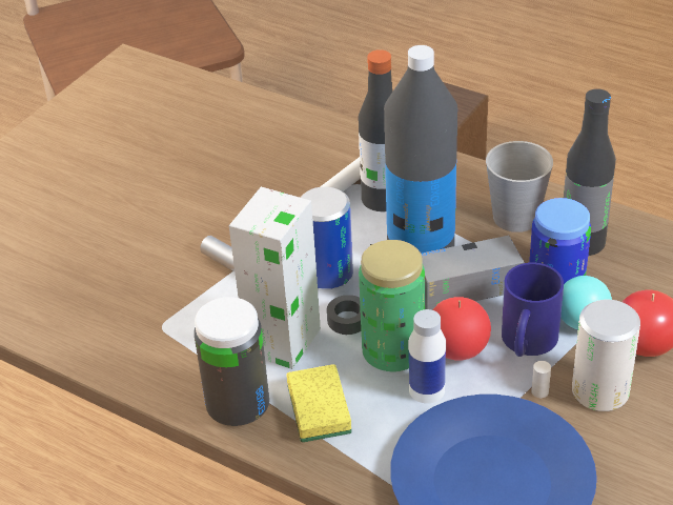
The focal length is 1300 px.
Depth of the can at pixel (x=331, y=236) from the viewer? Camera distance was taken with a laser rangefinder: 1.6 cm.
Roughly 1.6 m. The 1.6 cm figure must have the wrong number or unit.
